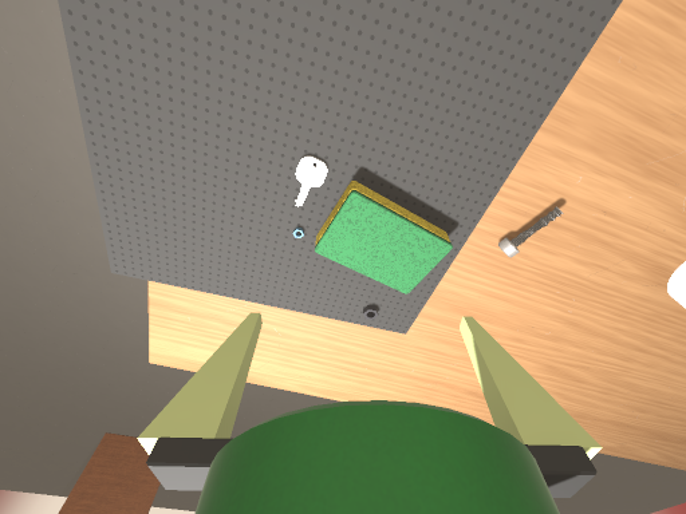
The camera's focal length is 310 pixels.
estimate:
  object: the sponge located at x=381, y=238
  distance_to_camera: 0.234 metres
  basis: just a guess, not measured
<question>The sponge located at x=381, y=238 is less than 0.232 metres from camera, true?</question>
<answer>Nope</answer>
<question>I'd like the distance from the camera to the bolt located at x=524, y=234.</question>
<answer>Approximately 0.302 metres</answer>
